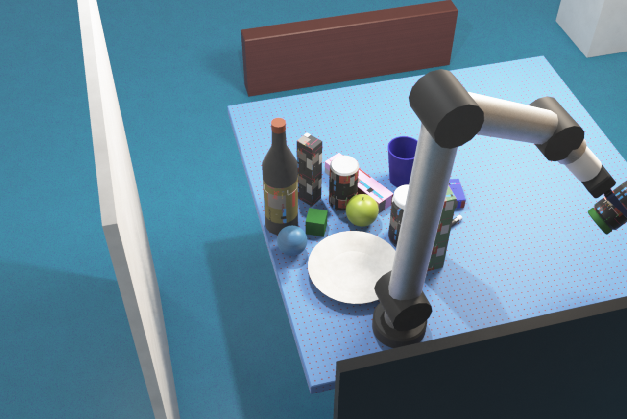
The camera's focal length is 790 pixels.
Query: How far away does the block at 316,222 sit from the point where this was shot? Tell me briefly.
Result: About 1.76 metres from the camera.
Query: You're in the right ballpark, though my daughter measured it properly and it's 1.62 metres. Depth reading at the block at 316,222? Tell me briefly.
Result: 1.62 metres.
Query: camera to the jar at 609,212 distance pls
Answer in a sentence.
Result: That's 1.44 metres.
